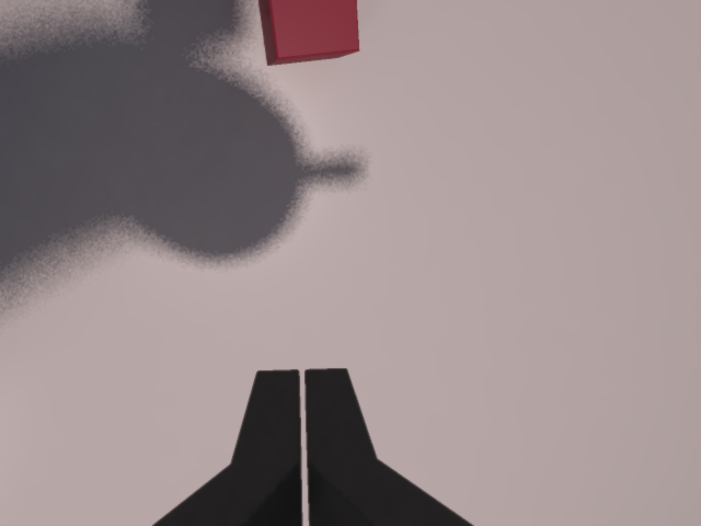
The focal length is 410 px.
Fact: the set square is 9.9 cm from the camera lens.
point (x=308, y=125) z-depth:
19.2 cm
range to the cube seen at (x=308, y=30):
14.8 cm
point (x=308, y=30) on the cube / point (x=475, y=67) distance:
9.7 cm
